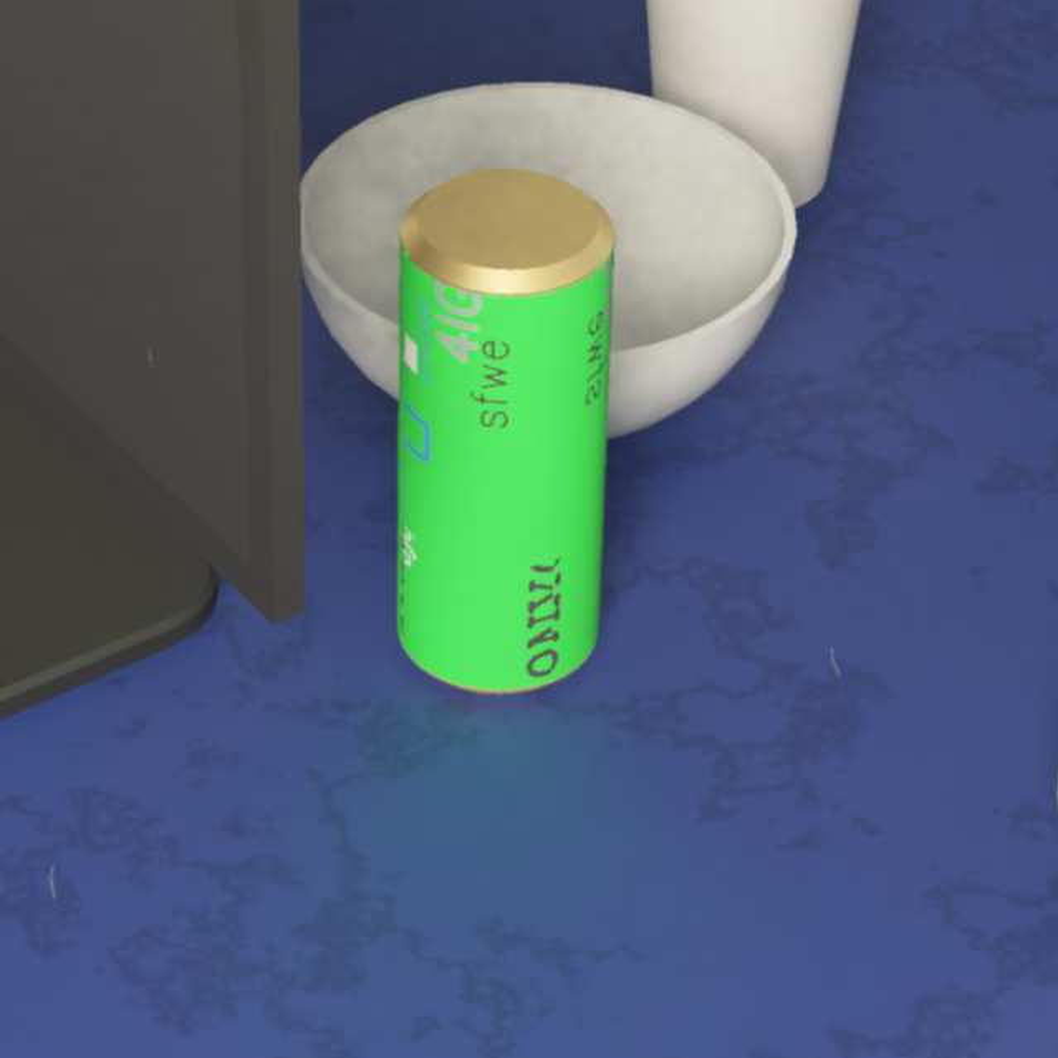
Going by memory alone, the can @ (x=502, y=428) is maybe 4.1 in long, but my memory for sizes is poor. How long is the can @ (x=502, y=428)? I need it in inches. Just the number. 5.5
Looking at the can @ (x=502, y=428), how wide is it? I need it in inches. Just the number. 2.1
